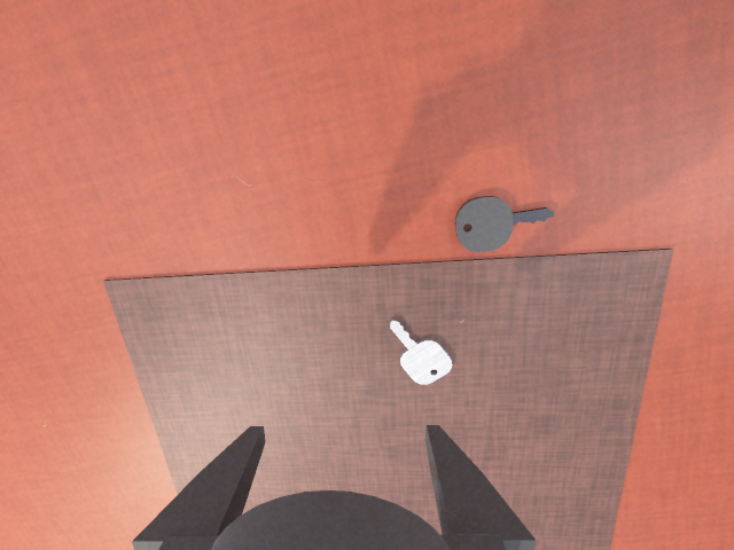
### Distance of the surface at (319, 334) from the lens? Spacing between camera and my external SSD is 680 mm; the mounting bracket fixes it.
201 mm

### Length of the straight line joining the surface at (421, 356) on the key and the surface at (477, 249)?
66 mm

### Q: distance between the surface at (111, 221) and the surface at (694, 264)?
293 mm

